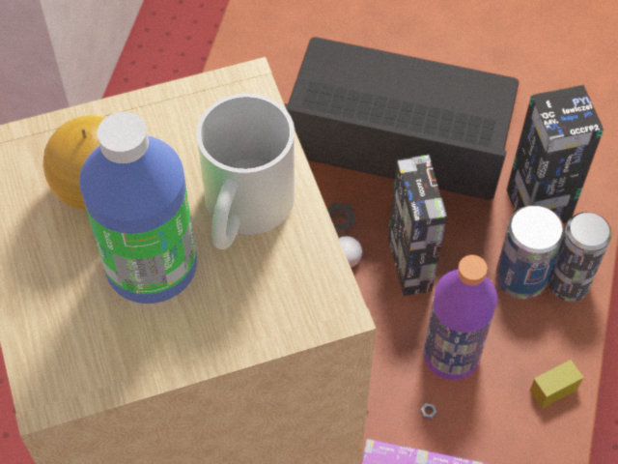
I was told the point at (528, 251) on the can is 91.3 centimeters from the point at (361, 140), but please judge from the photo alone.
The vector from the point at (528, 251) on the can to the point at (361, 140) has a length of 24.5 centimeters.
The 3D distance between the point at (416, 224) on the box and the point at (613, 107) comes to 45.7 centimeters.
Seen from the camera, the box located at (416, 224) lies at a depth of 134.8 centimeters.
